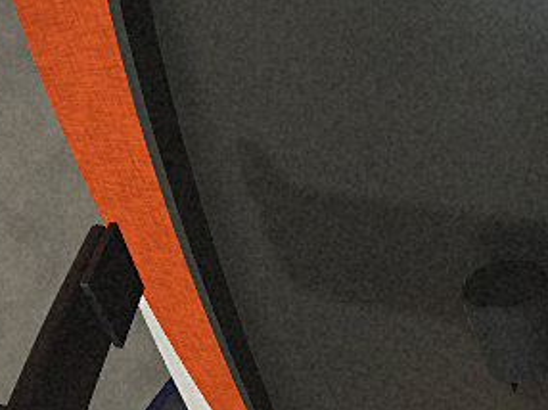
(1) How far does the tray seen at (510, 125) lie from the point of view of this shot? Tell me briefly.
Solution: 133 mm.
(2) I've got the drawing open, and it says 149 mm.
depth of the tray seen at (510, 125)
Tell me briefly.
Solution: Depth: 149 mm.
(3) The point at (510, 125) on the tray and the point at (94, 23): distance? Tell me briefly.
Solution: Straight line: 158 mm.
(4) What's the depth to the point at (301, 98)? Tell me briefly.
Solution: It's 181 mm away.
